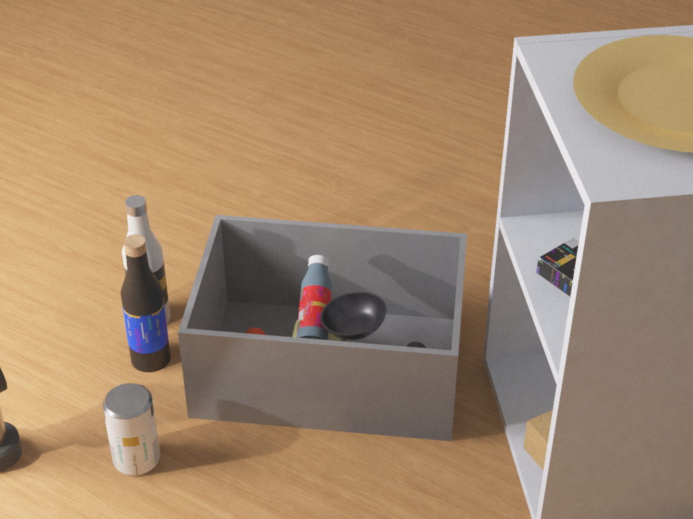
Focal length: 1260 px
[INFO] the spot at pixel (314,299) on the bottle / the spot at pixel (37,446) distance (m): 0.44
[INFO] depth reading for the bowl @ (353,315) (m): 1.81
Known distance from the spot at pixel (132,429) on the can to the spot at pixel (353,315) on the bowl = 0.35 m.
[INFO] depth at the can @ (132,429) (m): 1.66
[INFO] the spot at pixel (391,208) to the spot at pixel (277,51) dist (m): 0.56
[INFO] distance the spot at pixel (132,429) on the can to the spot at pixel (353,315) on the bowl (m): 0.35
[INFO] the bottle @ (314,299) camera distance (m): 1.78
